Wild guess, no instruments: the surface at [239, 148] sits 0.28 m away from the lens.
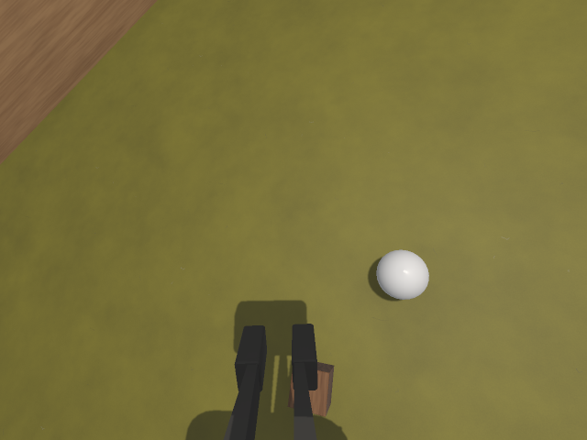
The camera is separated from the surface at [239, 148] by 0.329 m.
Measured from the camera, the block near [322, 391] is 0.203 m away.
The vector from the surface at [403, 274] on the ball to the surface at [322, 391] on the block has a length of 0.107 m.
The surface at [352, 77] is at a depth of 0.317 m.
